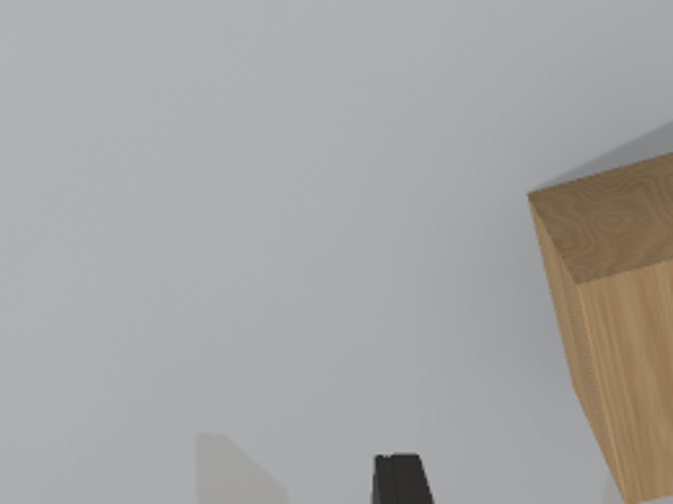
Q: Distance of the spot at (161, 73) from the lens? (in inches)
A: About 6.9 in
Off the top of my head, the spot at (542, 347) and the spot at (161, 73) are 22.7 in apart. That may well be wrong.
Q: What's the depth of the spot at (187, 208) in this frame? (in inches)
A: About 7.5 in
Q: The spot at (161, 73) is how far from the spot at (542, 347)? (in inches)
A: About 4.1 in
